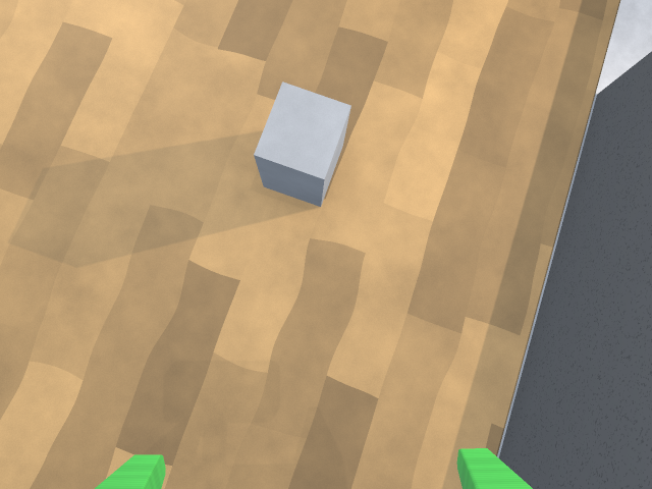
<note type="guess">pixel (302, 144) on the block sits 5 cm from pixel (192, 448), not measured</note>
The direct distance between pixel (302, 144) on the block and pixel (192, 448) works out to 25 cm.
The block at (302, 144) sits 34 cm from the camera.
